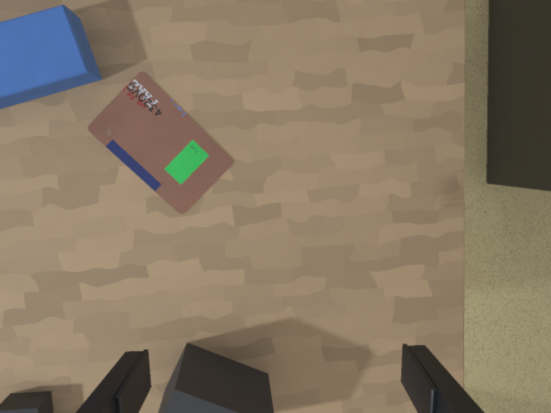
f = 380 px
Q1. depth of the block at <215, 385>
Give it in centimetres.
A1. ~24.6 cm

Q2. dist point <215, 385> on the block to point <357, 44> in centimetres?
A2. ~25 cm

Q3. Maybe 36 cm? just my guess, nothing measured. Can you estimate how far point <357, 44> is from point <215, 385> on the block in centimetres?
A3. ~25 cm

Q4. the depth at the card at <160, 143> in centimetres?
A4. ~25.9 cm

